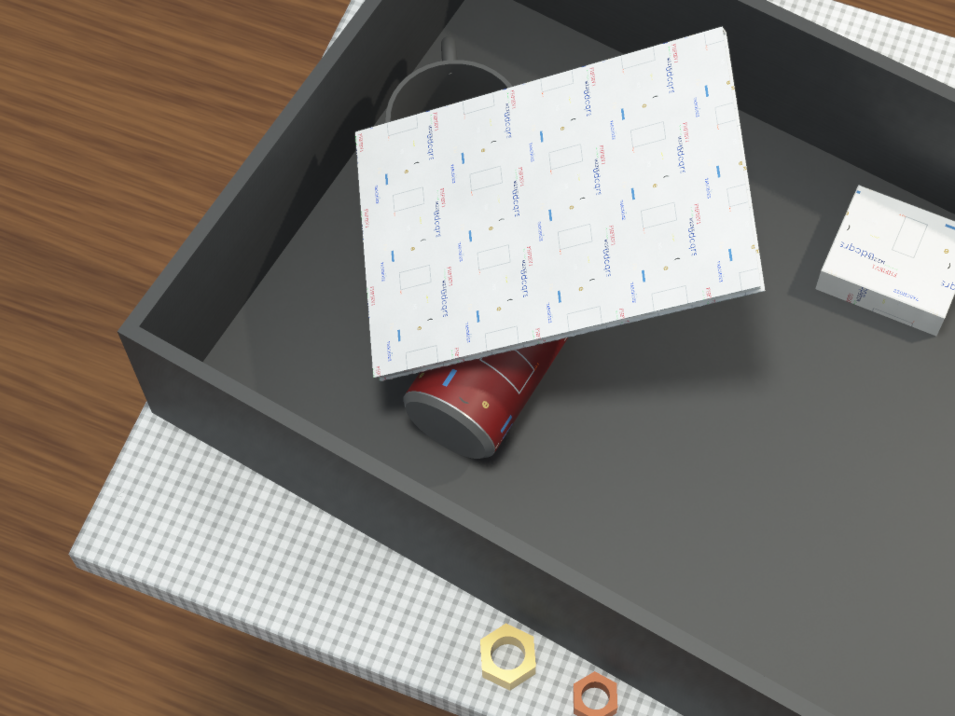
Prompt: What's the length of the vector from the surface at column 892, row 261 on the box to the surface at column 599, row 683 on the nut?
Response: ~33.5 centimetres

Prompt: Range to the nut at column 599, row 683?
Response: Looks like 115.1 centimetres.

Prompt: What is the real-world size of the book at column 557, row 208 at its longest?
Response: Roughly 24.5 centimetres.

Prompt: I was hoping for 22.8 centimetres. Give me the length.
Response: Estimated 24.5 centimetres.

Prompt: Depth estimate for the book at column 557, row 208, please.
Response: The camera is 115.5 centimetres from the book at column 557, row 208.

